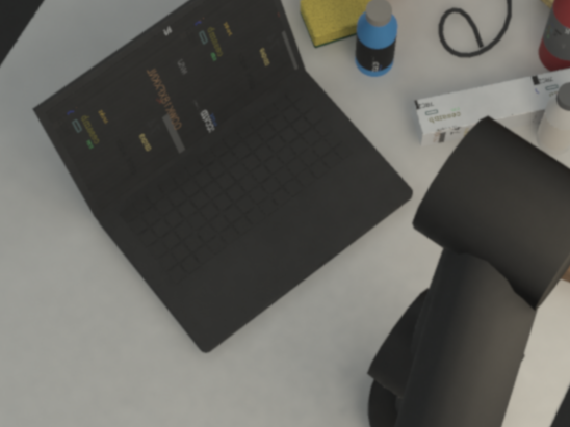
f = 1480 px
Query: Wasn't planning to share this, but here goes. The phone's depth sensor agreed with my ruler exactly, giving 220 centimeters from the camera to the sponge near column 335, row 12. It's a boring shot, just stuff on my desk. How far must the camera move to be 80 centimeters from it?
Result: 140 centimeters.
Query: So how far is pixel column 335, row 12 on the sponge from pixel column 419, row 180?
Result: 28.3 centimeters.
